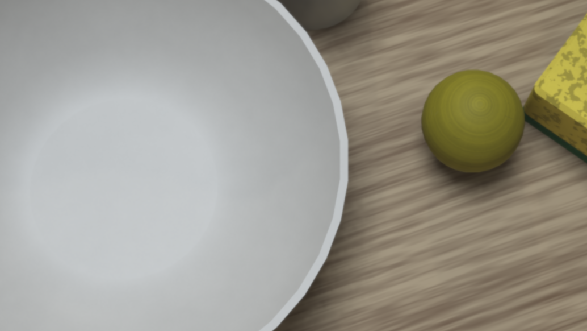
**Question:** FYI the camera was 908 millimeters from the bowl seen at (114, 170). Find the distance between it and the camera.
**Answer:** 908 millimeters.

